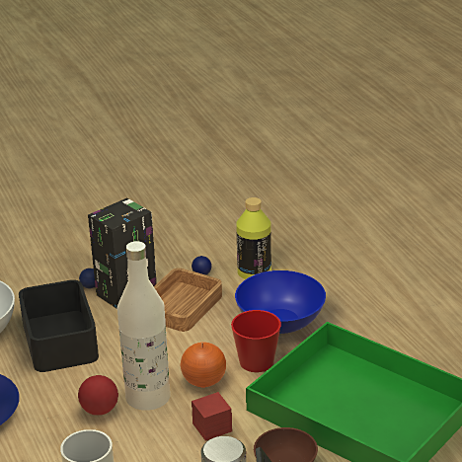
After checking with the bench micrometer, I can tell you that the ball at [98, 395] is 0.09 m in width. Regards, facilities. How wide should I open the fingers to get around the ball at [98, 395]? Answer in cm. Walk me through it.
Physical span ~ 9.0 cm (as stated)
No estimate is needed, so the answer is 9.0 cm.
